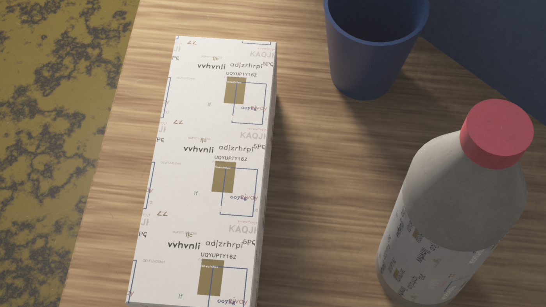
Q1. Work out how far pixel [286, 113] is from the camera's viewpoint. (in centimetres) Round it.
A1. Close to 53 centimetres.

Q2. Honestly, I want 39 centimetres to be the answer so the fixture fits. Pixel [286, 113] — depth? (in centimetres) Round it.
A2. That's 53 centimetres.

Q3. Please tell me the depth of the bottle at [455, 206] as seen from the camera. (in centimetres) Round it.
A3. Estimated at 33 centimetres.

